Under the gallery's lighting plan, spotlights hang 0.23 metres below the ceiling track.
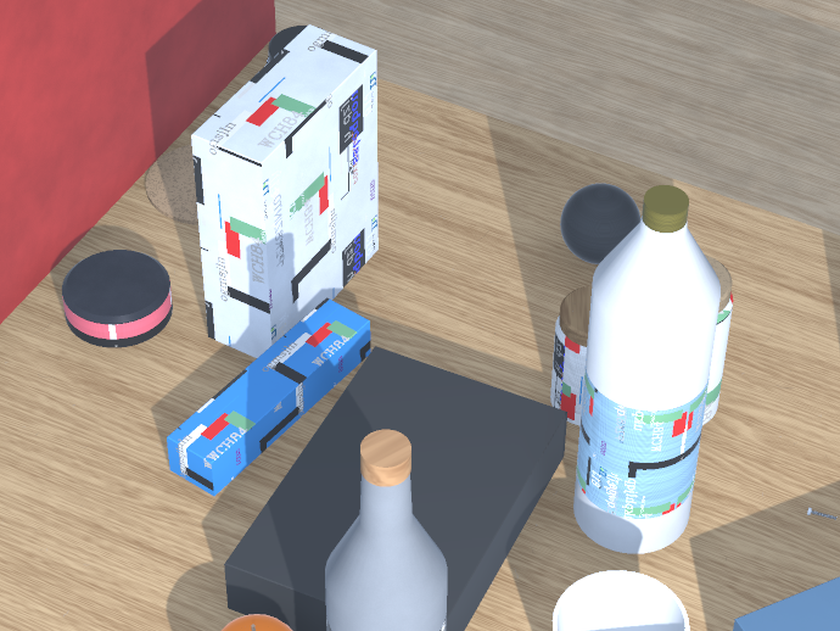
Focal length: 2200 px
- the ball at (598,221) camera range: 1.8 metres
